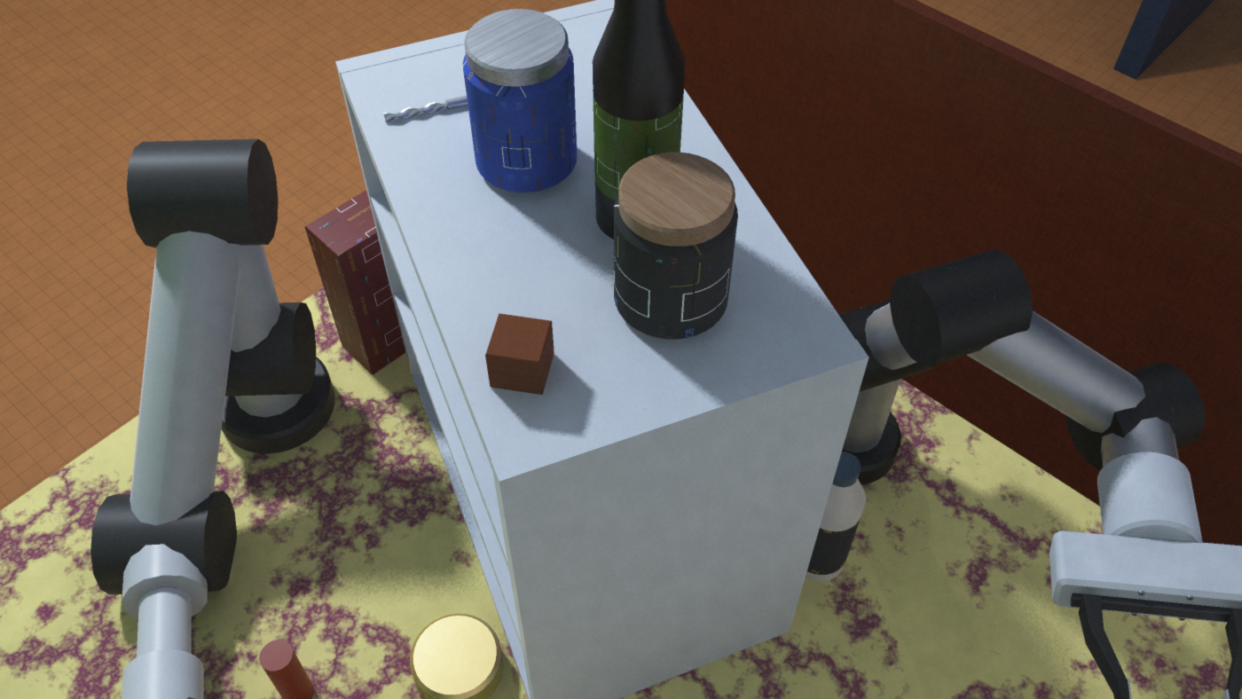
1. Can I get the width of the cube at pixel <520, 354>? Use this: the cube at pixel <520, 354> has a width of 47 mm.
47 mm.
